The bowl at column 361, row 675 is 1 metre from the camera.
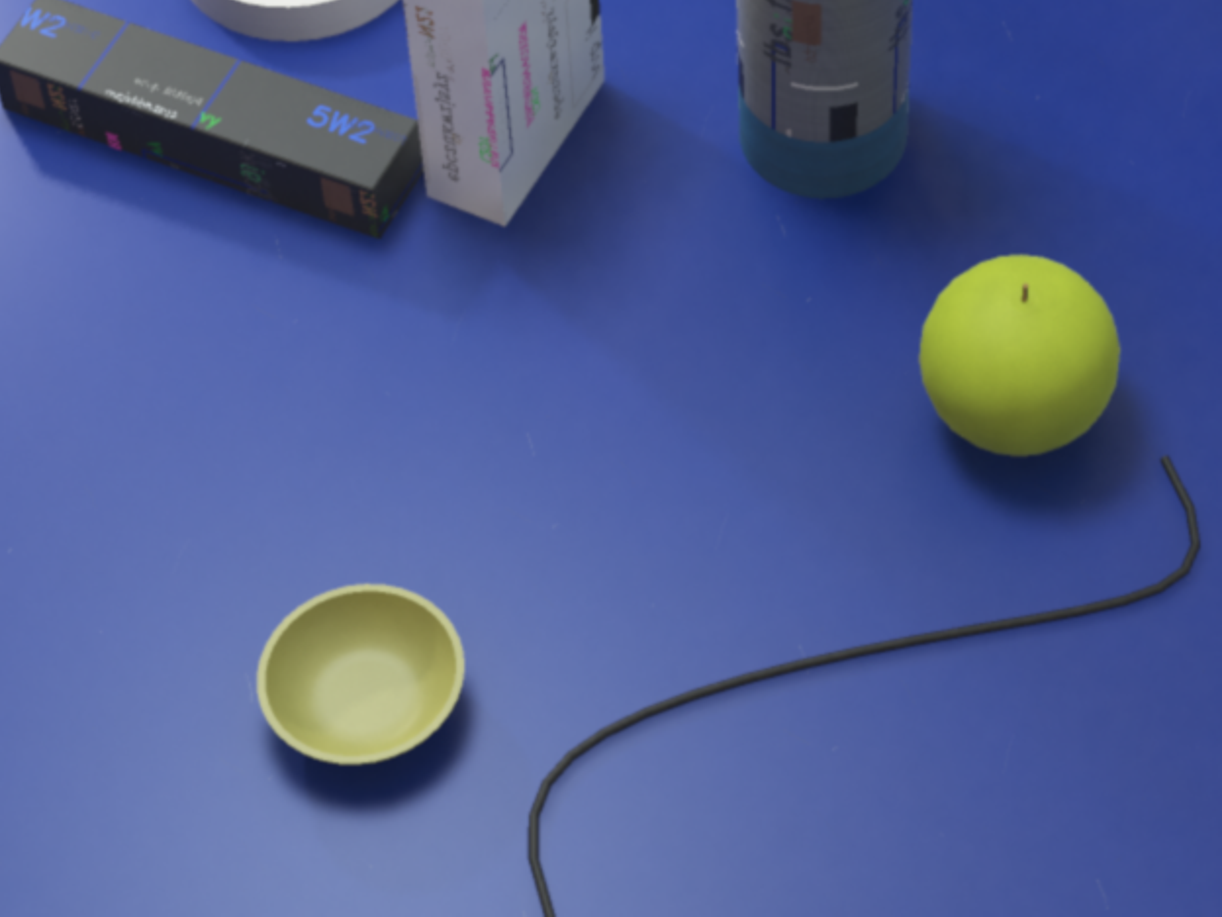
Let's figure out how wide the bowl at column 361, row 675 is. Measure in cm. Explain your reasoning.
Distance from the camera = 100.0 cm, as given
Edge pixels: (257, 674), (463, 674)
Apparent span = 463 - 257 = 206 px
Focal length ~ 3520 px
True span = distance from the camera * apparent span / focal length = 100.0 * 206 / 3520 = 5.9 cm
